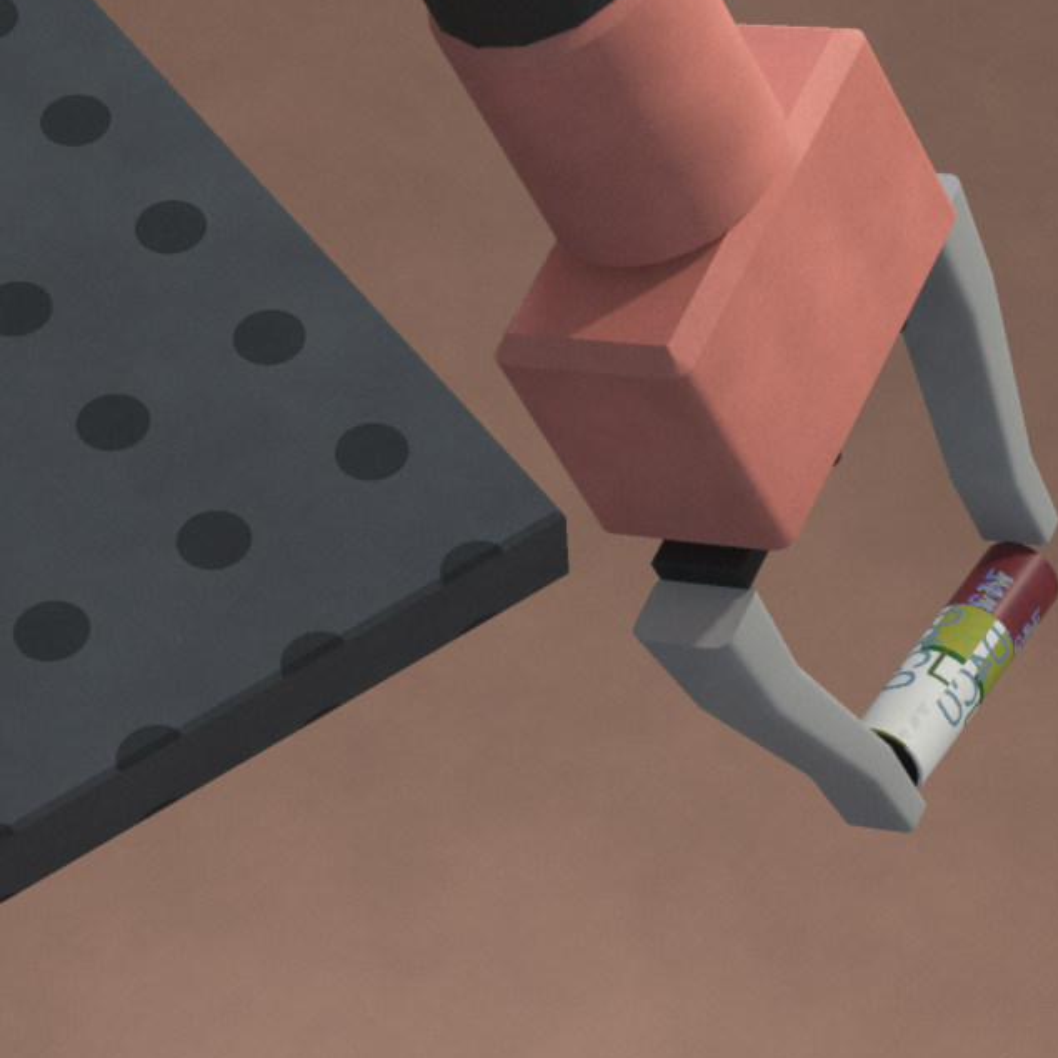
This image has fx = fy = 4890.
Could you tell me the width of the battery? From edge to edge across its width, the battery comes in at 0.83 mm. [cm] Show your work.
0.83 mm can't be right, so I'll go by the picture.
Depth: about 102.1 cm
Opposite edges: (927, 633), (995, 684)
Apparent span = sqrt((995 - 927)^2 + (684 - 633)^2) = 85 px
Physical span = depth * apparent span / focal length = 102.1 * 85 / 4890 = 1.8 cm
